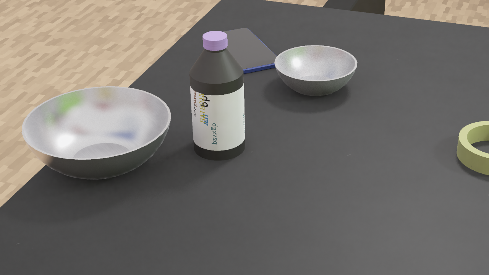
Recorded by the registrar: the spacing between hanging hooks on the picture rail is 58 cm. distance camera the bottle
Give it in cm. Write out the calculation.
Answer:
Actual size ≈ 16.5 cm
Opposite edges: (215, 31), (219, 160)
Size in pixels = √((219 − 215)² + (160 − 31)²) = 129 px
Focal length ≈ 840 px
Depth = focal length × actual size ÷ size in pixels = 840 × 16.5 ÷ 129 = 107.4 cm
